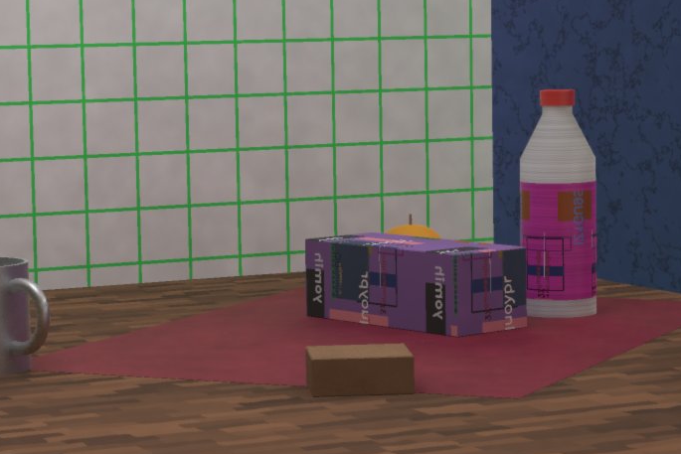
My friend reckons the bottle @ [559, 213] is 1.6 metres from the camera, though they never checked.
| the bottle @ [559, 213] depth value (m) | 2.1 |
